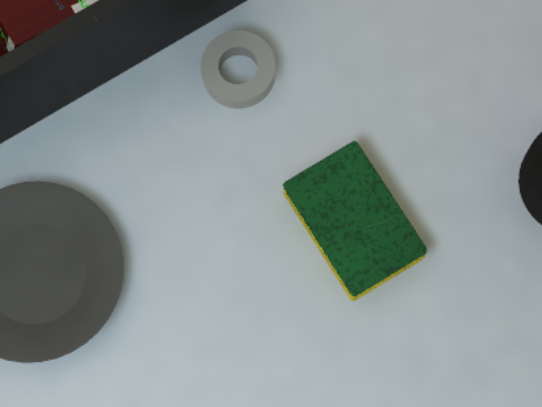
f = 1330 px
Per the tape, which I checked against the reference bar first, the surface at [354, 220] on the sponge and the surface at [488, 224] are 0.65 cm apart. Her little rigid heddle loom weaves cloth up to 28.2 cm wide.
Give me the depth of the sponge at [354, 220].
103.6 cm
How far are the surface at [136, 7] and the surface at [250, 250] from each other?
21.3 cm
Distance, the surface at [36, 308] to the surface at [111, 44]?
21.8 cm
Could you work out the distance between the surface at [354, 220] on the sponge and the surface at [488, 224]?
It looks closer to 11.1 cm, so I'd double-check that 0.65 cm.
